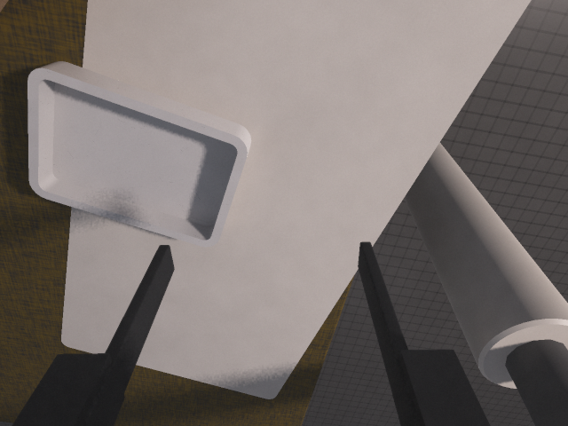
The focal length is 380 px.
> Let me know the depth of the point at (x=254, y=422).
The camera is 423 mm from the point at (x=254, y=422).
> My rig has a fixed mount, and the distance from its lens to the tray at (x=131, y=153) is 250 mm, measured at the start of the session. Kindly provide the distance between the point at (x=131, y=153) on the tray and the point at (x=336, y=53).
It comes to 145 mm.
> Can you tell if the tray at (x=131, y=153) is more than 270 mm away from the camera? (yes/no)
no
